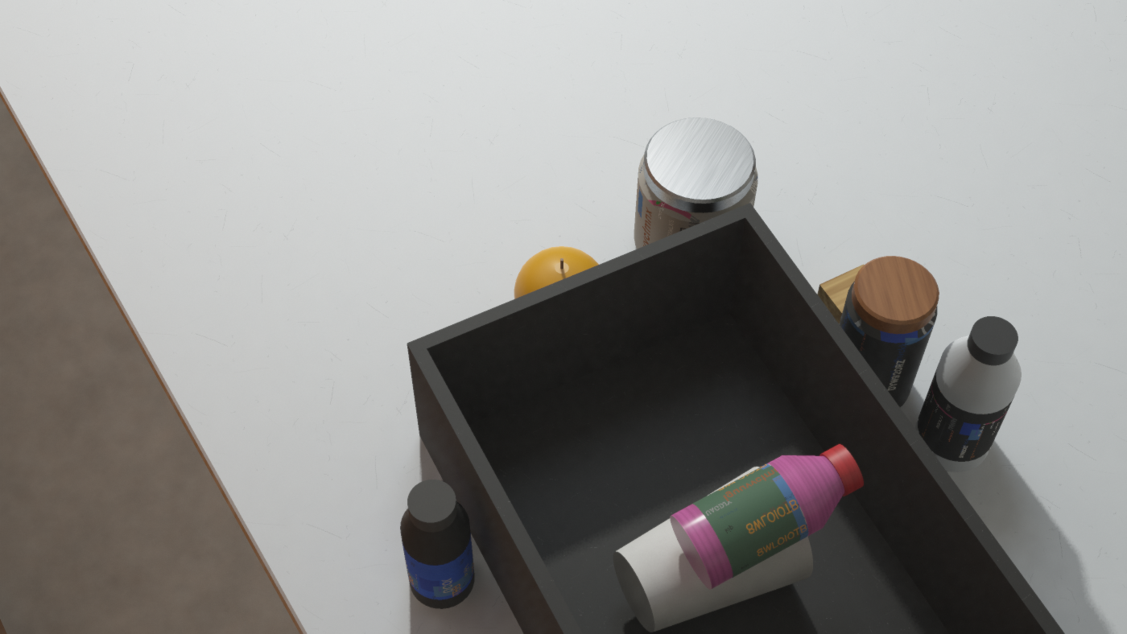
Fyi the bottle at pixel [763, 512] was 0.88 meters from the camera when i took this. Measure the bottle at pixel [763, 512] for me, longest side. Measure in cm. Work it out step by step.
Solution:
Distance: about 88.0 cm (as stated)
Endpoints: (685, 555), (856, 462)
Apparent span = sqrt((856 - 685)^2 + (555 - 462)^2) = 195 px
Focal length: about 1580 px
Actual span = distance * apparent span / focal length = 88.0 * 195 / 1580 = 10.9 cm
